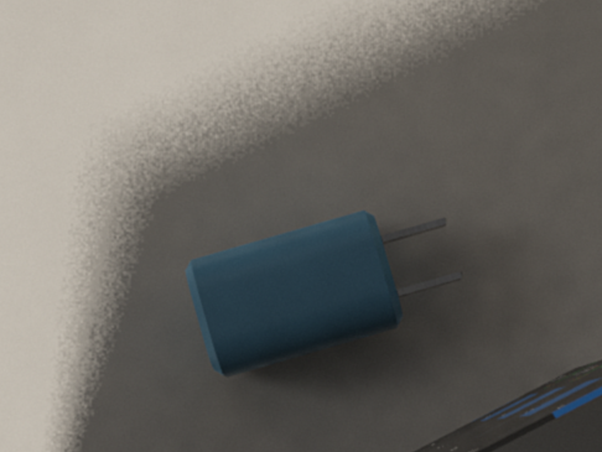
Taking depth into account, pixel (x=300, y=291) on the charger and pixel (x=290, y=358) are 22 mm apart.
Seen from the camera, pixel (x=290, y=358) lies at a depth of 473 mm.
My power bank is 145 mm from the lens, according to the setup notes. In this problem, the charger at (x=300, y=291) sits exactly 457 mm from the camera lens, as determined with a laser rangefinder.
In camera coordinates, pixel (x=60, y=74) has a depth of 491 mm.
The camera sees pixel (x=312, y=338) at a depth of 459 mm.
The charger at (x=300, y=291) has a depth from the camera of 457 mm.
